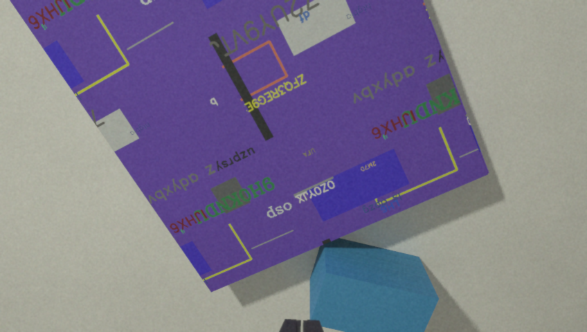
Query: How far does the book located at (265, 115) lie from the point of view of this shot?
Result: 18.5 centimetres.
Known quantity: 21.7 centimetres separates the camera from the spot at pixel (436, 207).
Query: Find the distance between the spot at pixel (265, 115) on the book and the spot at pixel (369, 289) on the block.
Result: 9.9 centimetres.
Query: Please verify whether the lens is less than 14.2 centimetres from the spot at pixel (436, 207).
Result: No.
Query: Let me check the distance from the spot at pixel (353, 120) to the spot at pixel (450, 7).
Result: 6.9 centimetres.
